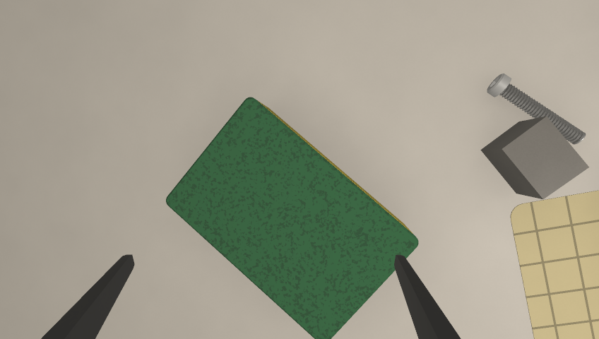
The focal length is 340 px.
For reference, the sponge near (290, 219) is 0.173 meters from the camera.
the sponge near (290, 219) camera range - 0.173 meters
